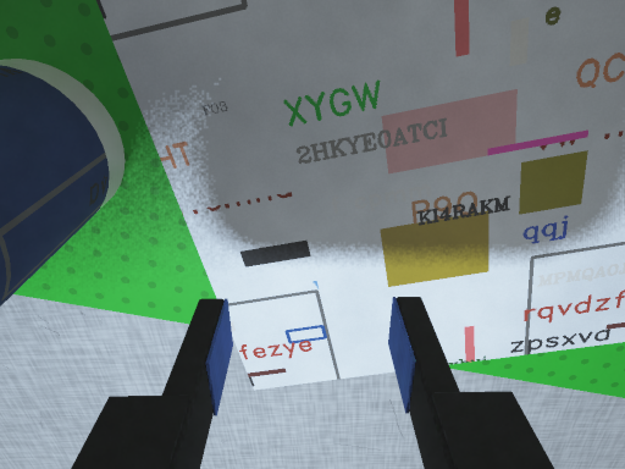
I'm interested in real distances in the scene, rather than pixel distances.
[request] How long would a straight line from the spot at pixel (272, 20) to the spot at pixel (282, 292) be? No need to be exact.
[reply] 5 inches
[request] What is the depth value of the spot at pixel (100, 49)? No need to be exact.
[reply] 6 inches
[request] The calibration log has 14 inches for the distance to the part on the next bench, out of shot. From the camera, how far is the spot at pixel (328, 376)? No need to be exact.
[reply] 9 inches
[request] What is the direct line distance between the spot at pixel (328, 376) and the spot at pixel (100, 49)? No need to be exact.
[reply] 7 inches
